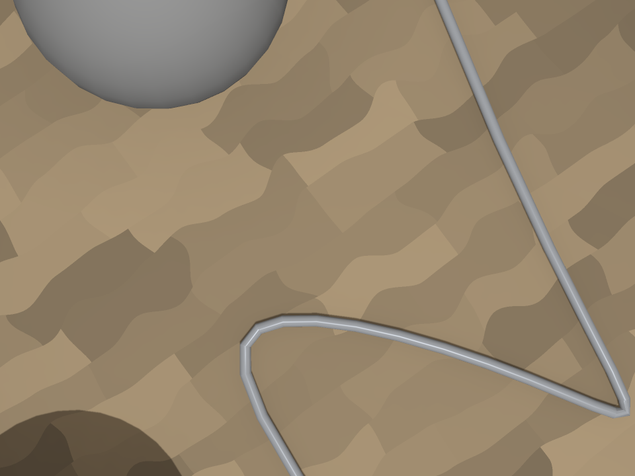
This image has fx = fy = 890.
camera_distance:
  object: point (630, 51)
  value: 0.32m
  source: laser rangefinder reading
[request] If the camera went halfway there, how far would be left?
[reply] 0.16m
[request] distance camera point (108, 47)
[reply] 0.25m
